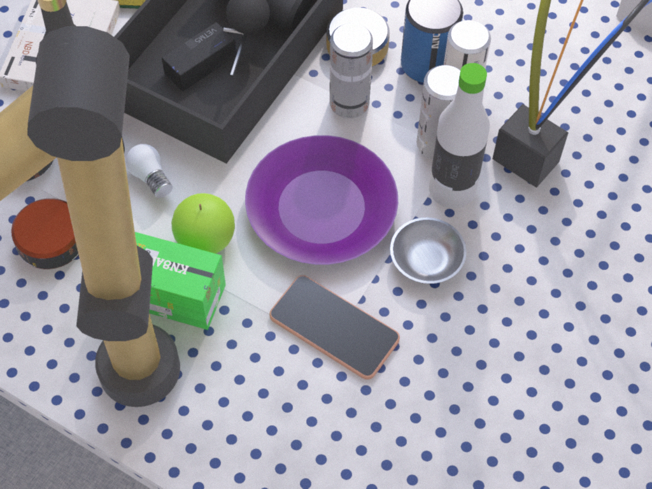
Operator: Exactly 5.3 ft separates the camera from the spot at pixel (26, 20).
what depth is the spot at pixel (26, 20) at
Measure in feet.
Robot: In camera coordinates, the spot at pixel (26, 20) has a depth of 5.3 ft.
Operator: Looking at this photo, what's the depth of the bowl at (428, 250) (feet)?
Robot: The camera sees the bowl at (428, 250) at a depth of 4.8 ft.
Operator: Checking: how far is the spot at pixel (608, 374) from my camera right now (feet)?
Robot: Along the camera's viewing axis, the spot at pixel (608, 374) is 4.5 ft out.
